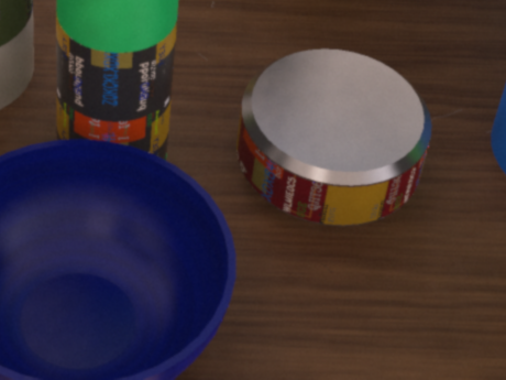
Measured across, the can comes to 0.08 m.
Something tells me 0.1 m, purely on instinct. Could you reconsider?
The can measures 0.08 m across.
